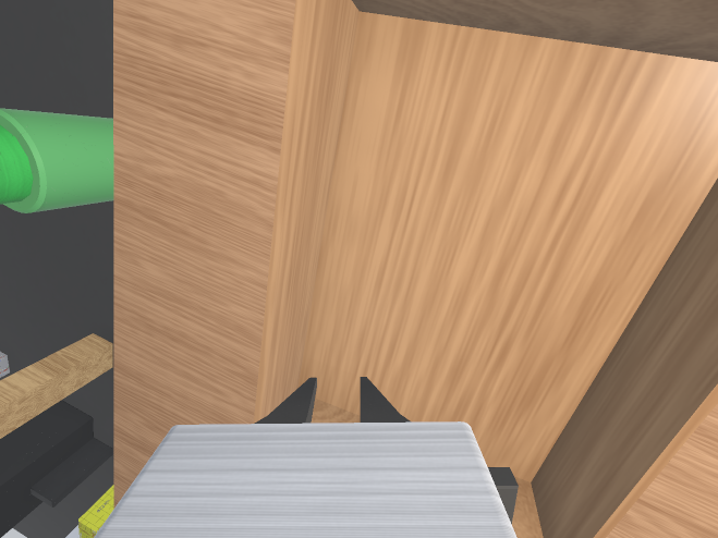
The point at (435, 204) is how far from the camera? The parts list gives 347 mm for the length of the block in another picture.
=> roughly 208 mm
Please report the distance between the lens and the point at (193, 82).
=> roughly 227 mm
